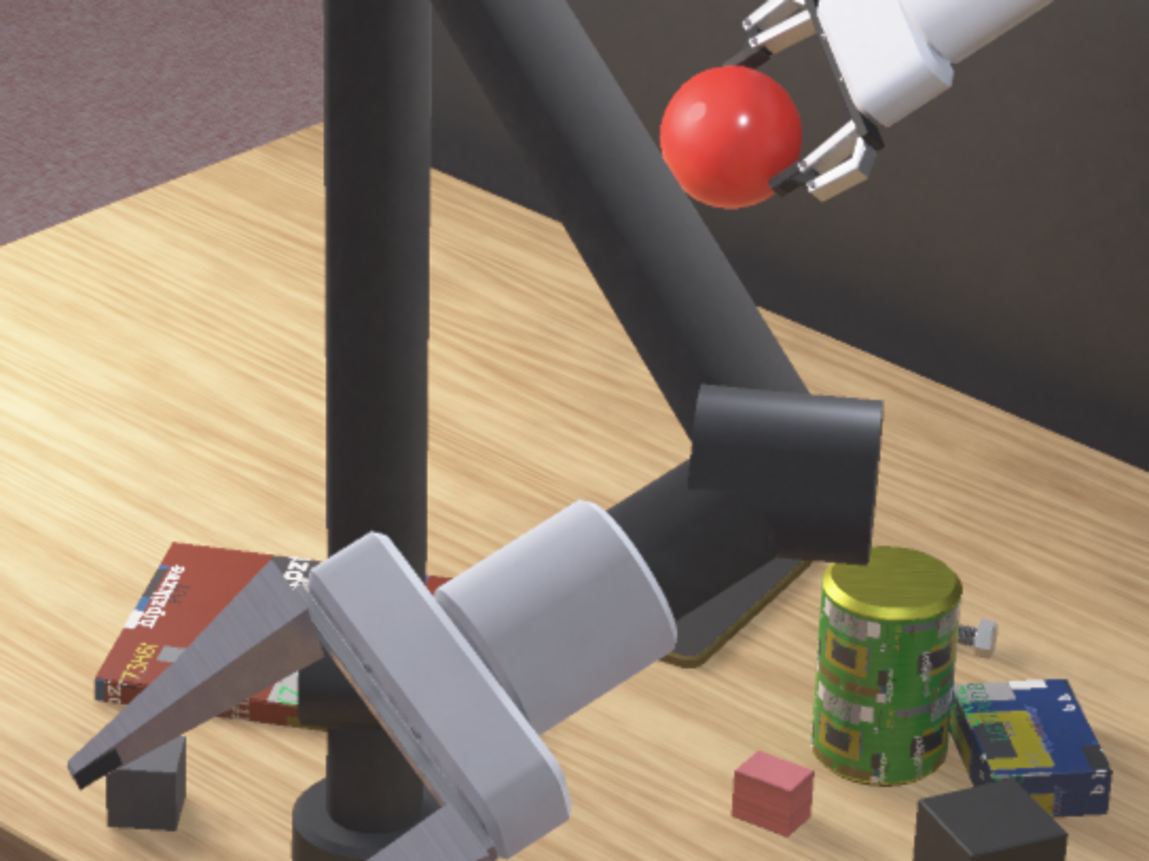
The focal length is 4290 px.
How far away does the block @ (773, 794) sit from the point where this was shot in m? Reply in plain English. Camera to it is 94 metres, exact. About 2.23 metres, going by the photo. Is 94 metres a typo?
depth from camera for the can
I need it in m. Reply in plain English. Roughly 2.24 metres from the viewpoint.
